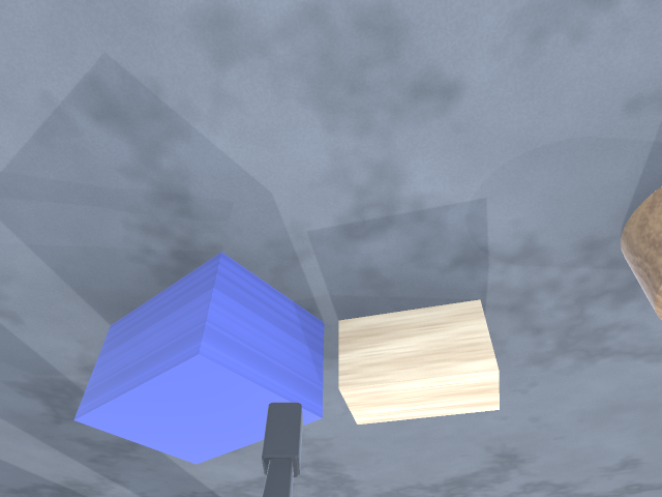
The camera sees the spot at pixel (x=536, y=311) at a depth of 199 mm.
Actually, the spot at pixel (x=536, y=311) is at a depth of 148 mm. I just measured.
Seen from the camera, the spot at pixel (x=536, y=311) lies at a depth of 148 mm.
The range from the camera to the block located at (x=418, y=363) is 135 mm.
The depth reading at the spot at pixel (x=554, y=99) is 97 mm.
